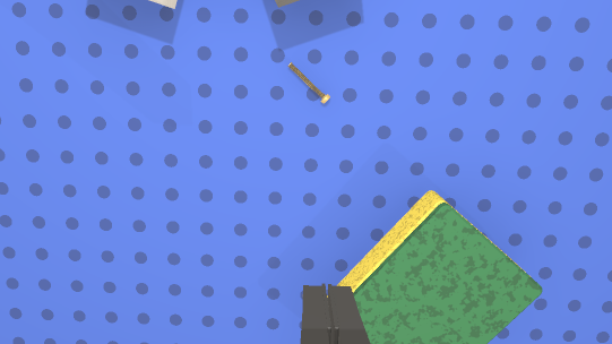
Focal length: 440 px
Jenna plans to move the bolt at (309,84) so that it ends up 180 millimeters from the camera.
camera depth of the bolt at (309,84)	203 millimeters.
